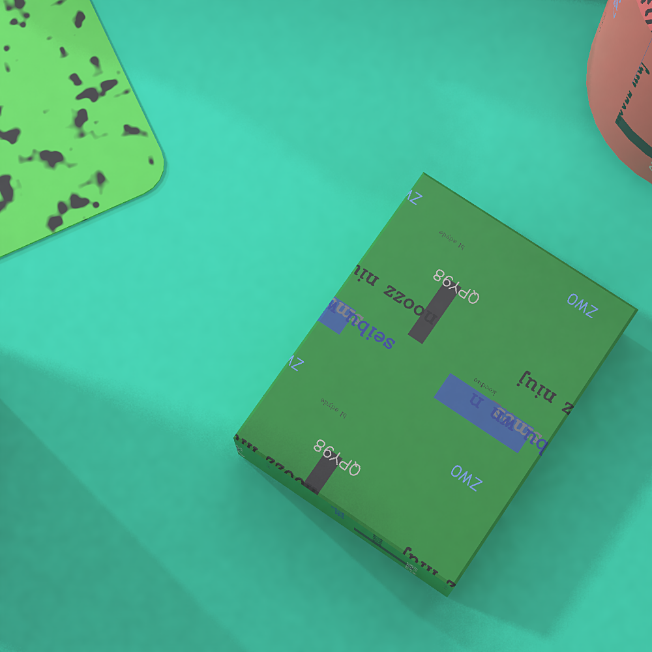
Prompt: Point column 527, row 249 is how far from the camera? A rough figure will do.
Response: 45 centimetres

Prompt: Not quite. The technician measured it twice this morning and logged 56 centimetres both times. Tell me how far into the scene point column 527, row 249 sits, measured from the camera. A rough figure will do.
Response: 56 centimetres

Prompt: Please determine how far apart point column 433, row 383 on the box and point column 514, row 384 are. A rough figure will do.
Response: 3 centimetres

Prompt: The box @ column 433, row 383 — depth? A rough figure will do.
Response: 55 centimetres

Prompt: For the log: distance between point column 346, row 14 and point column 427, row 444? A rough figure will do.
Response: 18 centimetres

